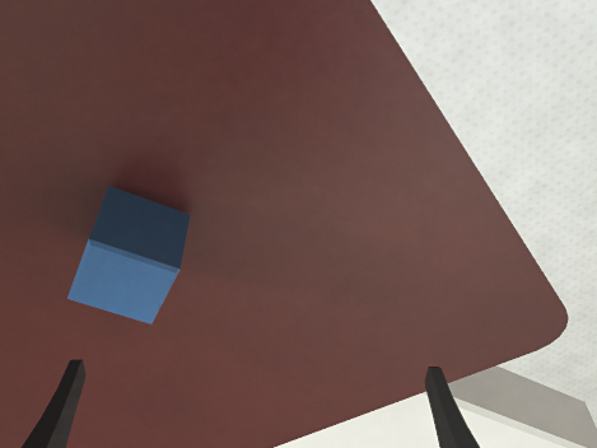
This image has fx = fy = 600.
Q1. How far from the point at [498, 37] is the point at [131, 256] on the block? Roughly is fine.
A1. Around 111 centimetres.

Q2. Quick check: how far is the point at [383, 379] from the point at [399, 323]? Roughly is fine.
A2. I'd say 3 centimetres.

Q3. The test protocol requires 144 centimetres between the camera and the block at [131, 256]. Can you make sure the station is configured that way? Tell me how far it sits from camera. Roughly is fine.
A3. Somewhere near 14 centimetres.

